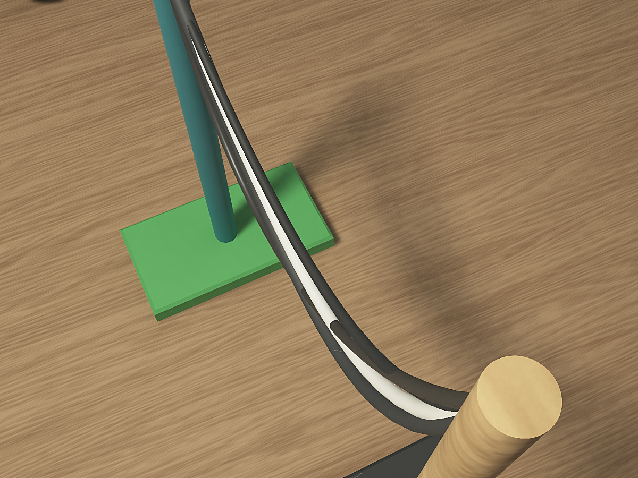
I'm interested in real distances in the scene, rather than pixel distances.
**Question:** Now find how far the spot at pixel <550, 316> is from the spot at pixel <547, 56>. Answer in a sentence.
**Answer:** Measured point to point, the spot at pixel <547, 56> and the spot at pixel <550, 316> are 21.8 cm apart.

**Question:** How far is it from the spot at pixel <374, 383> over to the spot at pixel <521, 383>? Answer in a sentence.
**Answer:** The 3D distance between the spot at pixel <374, 383> and the spot at pixel <521, 383> comes to 10.2 cm.

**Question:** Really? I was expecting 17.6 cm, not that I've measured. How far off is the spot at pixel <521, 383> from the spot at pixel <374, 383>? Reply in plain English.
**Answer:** Straight-line distance, the spot at pixel <374, 383> to the spot at pixel <521, 383>: 10.2 cm.

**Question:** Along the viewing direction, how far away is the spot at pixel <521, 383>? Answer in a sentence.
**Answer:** The spot at pixel <521, 383> is at a depth of 12.9 cm.

